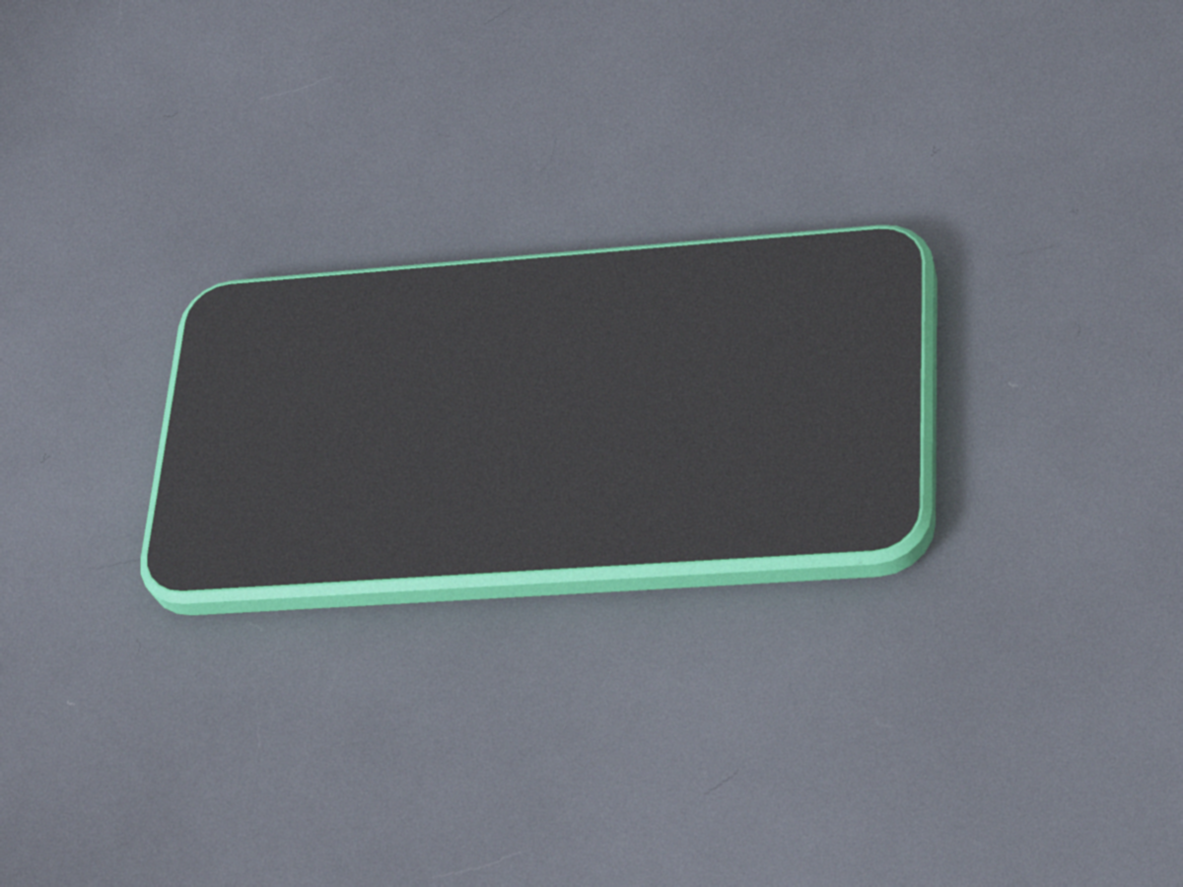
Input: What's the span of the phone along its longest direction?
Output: 6.3 inches.
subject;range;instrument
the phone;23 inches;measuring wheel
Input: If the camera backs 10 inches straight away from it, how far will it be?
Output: 33 inches.
